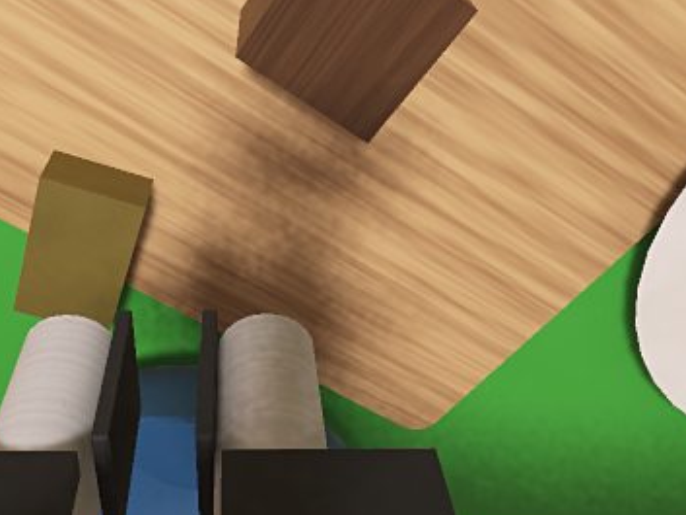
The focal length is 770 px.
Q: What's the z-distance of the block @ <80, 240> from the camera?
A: Depth: 30.8 cm.
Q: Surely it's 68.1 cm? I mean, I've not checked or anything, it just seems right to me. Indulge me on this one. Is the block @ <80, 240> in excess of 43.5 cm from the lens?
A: no
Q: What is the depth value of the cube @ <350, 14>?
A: That's 24 cm.
